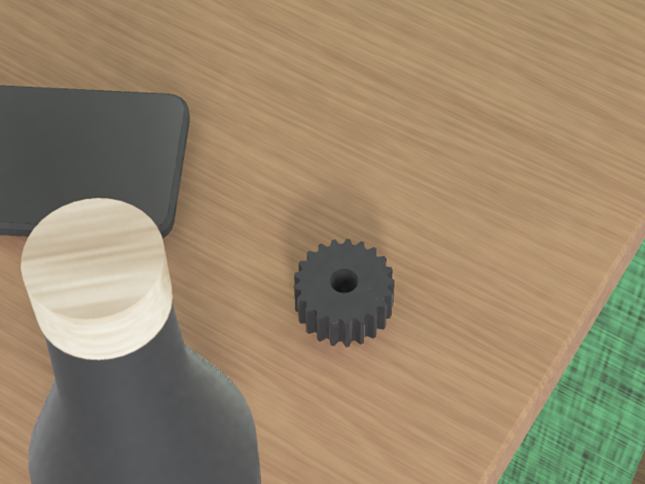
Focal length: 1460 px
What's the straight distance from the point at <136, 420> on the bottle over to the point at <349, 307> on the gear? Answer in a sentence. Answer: Between the point at <136, 420> on the bottle and the point at <349, 307> on the gear, the distance is 8.5 in.
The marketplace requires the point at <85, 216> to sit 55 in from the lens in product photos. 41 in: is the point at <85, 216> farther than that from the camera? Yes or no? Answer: no
